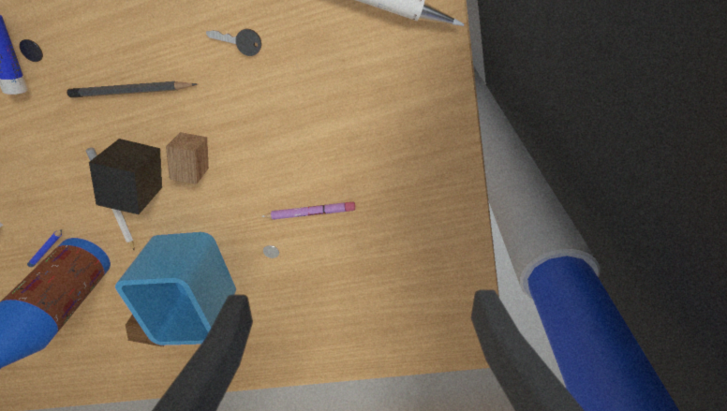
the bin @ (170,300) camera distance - 53.6 centimetres
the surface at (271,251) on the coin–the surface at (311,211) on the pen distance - 9.3 centimetres
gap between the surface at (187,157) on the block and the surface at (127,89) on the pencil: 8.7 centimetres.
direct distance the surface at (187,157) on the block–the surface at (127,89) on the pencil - 8.7 centimetres
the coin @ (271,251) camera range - 50.7 centimetres
